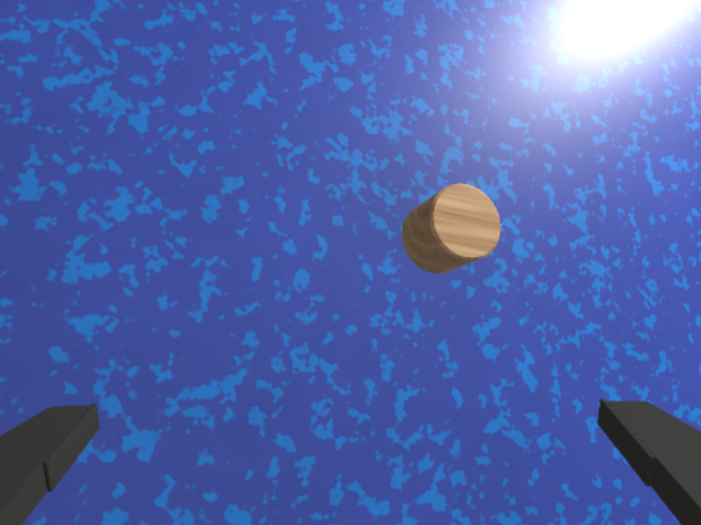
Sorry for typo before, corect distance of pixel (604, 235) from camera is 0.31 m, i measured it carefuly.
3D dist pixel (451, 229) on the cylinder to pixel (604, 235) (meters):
0.11
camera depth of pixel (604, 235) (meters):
0.31
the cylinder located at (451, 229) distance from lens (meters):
0.24
